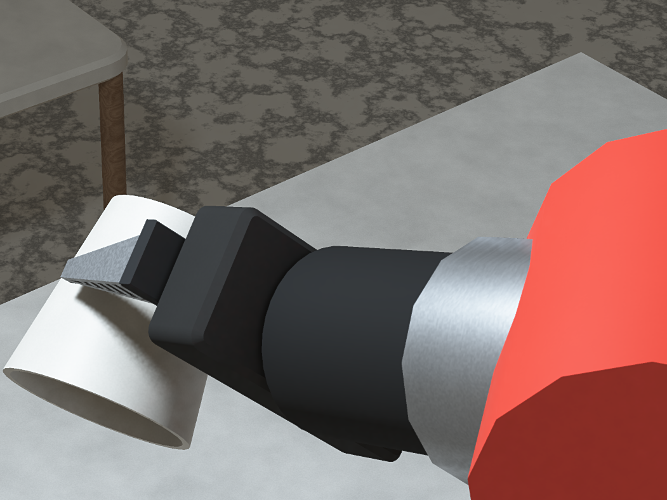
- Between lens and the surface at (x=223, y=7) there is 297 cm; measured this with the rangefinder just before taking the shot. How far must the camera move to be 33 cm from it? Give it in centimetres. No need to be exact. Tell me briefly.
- Going by the figure you gave, it's 264 cm.
